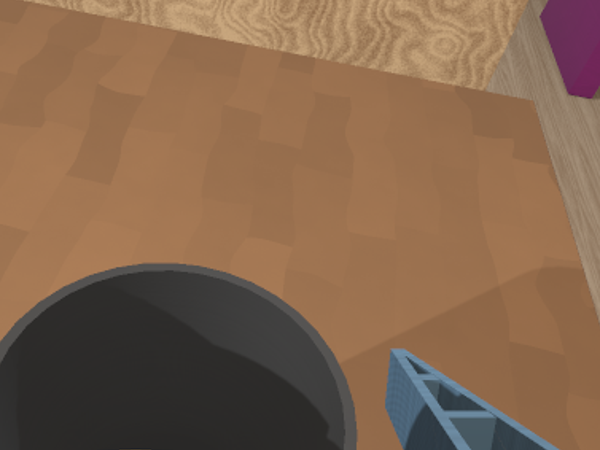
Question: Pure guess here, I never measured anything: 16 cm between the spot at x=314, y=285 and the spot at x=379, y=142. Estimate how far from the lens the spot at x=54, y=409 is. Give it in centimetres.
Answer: 17.9 cm.

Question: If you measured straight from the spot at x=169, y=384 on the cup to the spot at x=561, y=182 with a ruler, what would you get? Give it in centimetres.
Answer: 159.1 cm.

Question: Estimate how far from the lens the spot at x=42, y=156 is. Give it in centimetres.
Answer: 35.3 cm.

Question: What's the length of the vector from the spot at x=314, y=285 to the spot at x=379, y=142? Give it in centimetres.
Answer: 13.9 cm.

